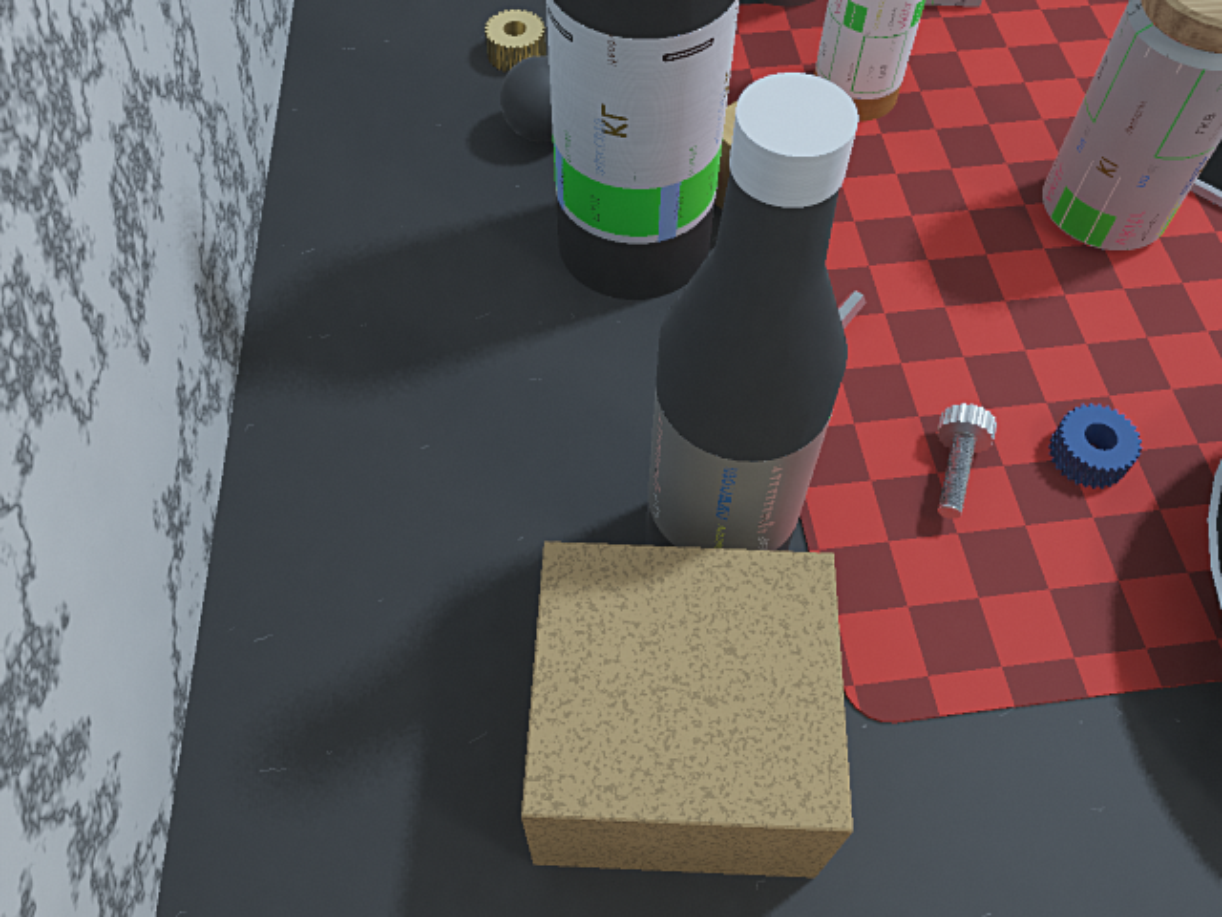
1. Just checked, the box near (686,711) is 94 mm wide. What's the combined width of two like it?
188 mm
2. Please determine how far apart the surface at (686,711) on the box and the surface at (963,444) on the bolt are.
about 181 mm
